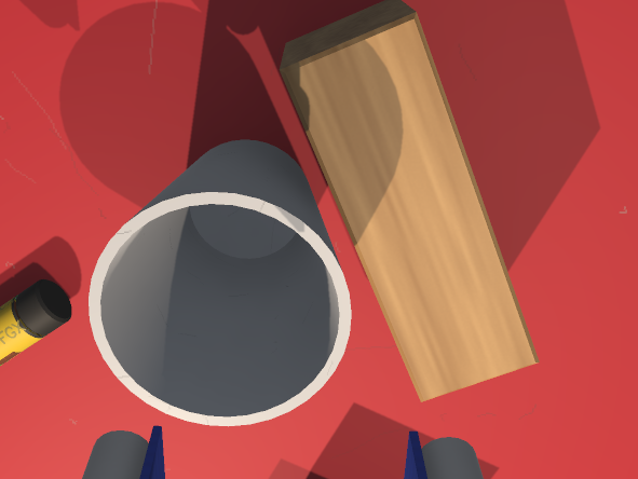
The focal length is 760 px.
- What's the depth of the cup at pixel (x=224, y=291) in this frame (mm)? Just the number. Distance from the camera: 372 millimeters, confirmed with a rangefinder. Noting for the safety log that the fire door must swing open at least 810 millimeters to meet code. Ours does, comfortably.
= 372
